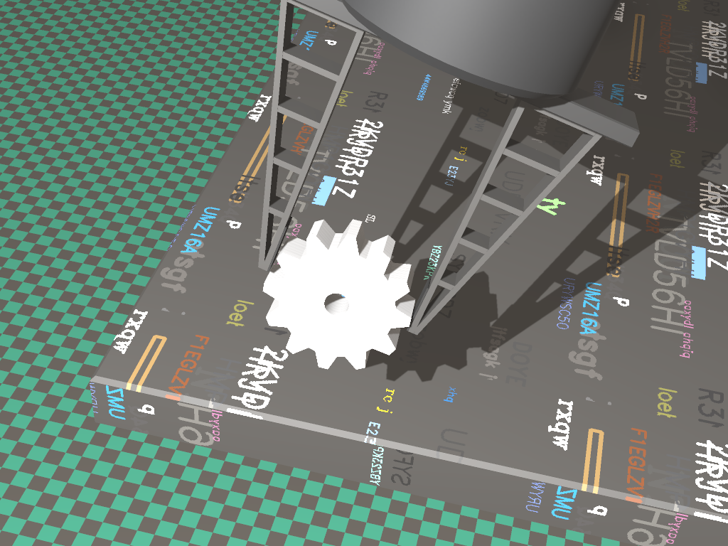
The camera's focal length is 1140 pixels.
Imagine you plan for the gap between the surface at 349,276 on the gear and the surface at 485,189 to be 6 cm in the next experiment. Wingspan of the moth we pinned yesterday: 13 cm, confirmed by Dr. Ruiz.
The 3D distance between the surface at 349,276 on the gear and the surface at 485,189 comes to 5 cm.
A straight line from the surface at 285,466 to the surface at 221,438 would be 120 cm long.
